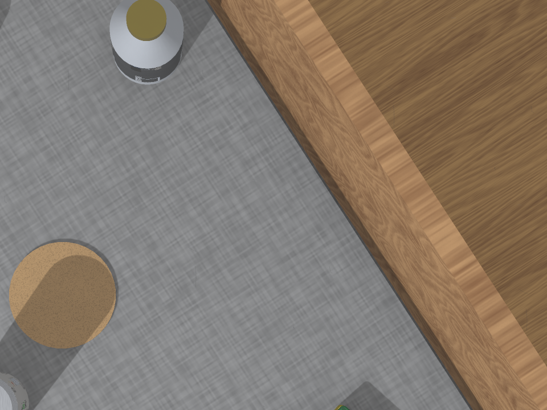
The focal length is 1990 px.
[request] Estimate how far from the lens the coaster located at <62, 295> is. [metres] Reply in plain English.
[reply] Depth: 1.62 meters.
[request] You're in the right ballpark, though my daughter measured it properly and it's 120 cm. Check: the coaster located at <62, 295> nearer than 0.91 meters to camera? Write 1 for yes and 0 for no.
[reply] 0
